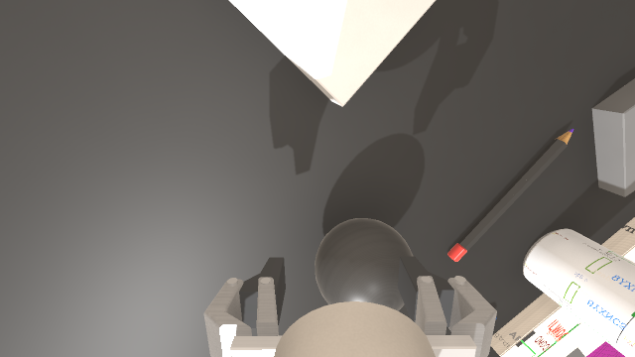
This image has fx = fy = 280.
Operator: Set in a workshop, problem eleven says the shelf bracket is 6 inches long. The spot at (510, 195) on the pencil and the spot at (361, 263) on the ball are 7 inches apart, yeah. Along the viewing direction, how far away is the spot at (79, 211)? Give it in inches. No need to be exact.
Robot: 7 inches.
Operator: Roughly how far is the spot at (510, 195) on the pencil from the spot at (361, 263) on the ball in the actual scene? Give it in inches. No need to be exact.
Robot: I get 7 inches.
